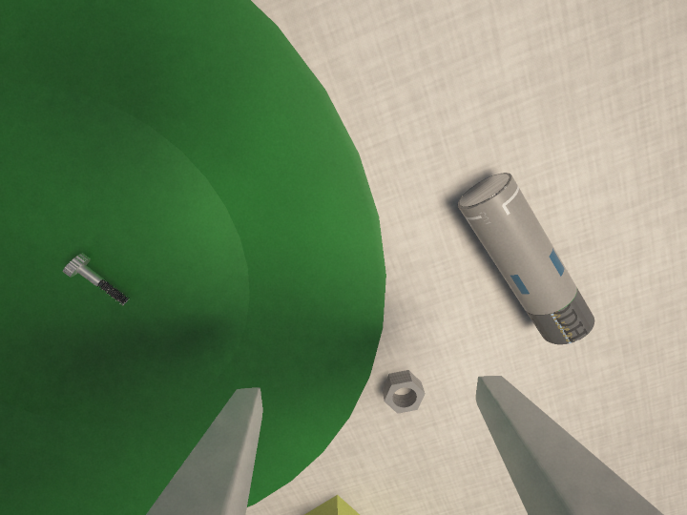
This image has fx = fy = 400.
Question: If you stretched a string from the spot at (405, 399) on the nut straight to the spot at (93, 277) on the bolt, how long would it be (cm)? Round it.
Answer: 14

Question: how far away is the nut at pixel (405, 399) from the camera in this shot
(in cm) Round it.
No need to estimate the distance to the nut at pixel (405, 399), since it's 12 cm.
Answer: 12

